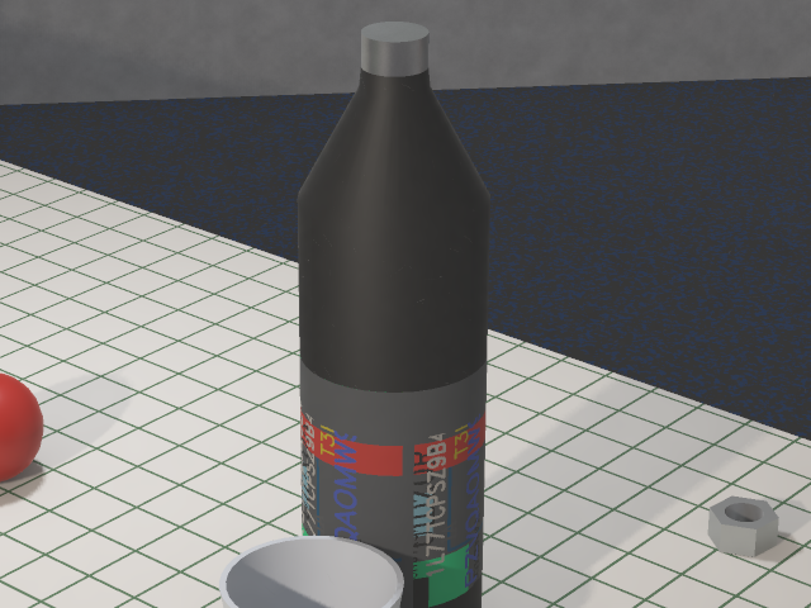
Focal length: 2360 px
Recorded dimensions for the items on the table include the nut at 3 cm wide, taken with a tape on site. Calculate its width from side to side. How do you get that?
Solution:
Actual size = 3.0 cm (your figure)
Answer: 3.0 cm
